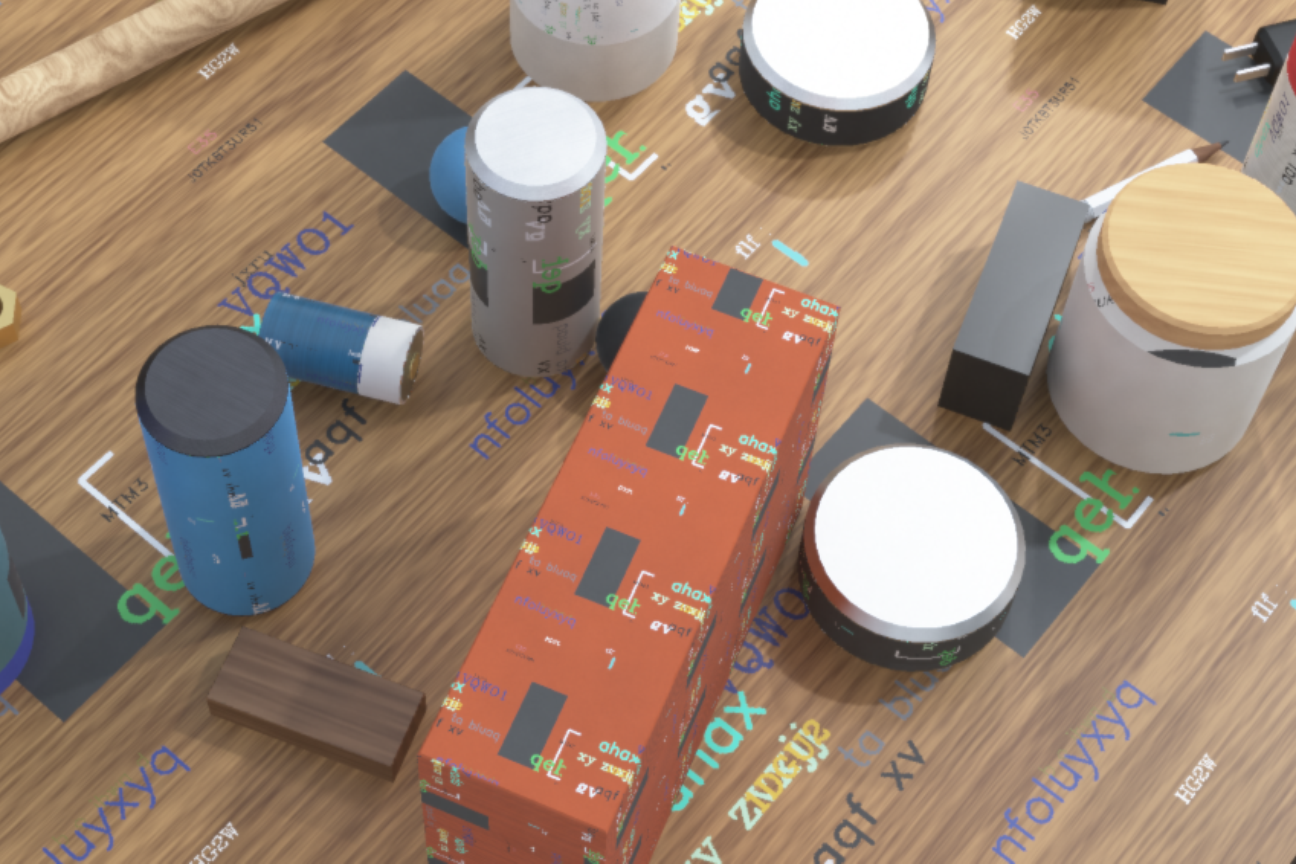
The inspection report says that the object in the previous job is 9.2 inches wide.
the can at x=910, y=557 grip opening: 3.3 inches.
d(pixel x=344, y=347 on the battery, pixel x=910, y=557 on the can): 9.4 inches.
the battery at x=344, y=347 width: 1.3 inches.
